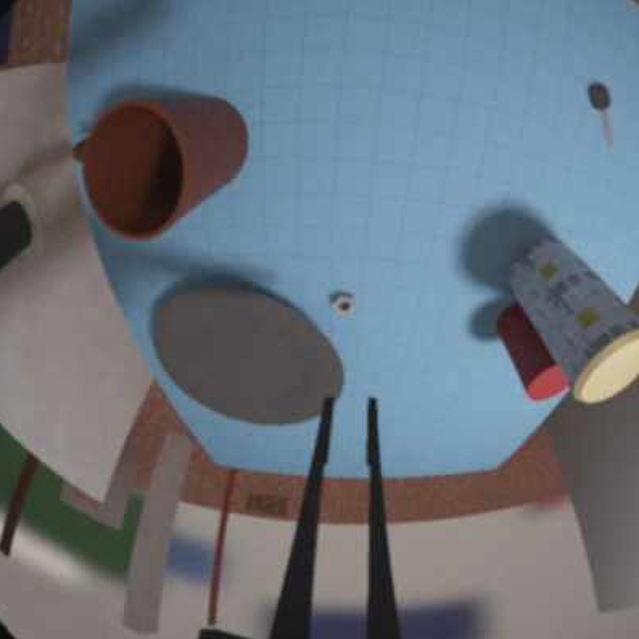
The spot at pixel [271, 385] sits 32.5 cm from the camera.
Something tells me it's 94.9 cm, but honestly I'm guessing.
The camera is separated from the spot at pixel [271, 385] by 32.5 cm.
